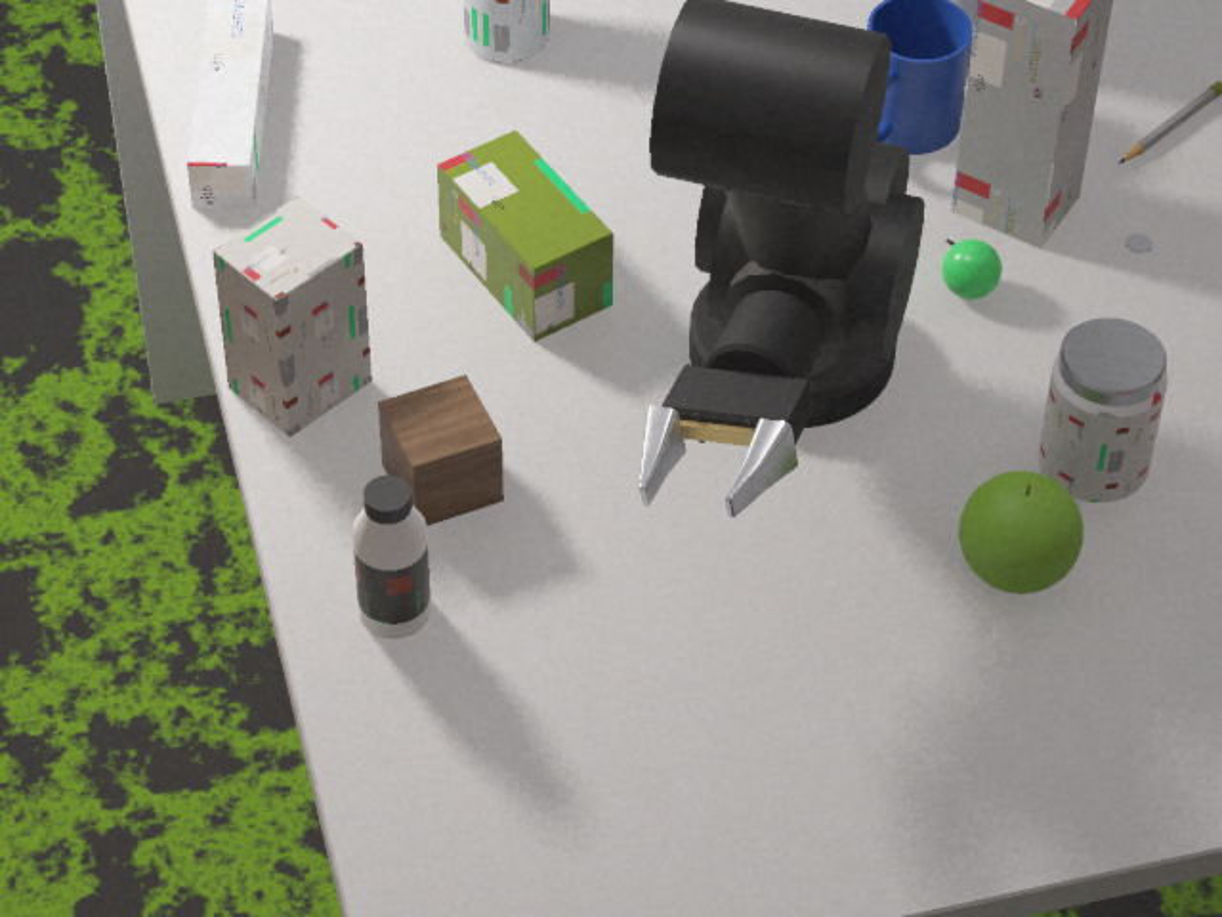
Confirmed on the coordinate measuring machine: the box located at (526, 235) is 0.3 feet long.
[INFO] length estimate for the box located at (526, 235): 0.3 feet
